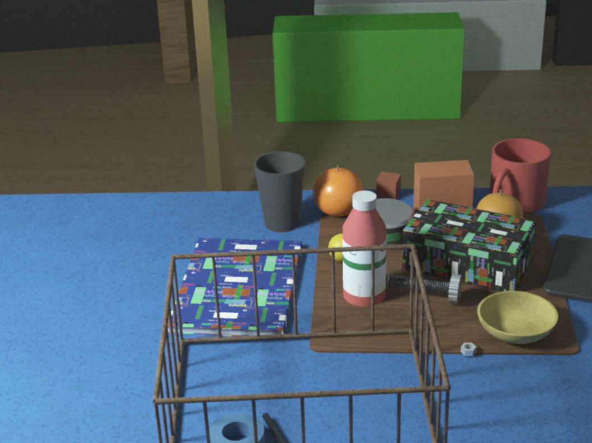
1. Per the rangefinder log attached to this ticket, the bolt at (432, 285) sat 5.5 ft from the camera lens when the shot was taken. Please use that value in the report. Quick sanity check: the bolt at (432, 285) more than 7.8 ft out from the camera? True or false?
false
